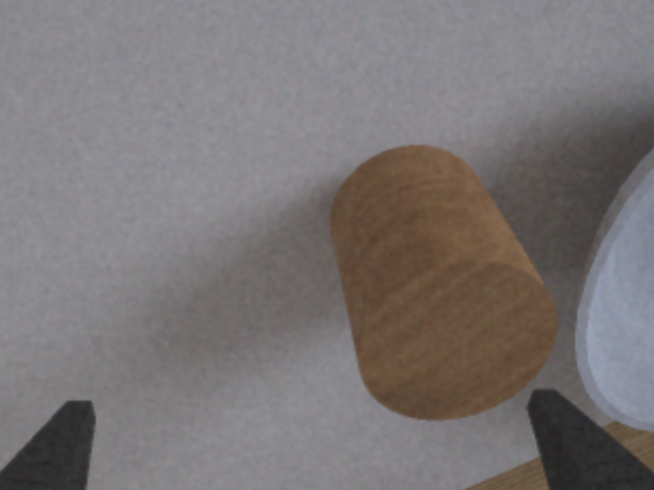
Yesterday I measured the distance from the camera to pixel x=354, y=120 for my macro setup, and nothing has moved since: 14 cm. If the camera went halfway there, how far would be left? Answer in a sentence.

That comes to 7 cm.

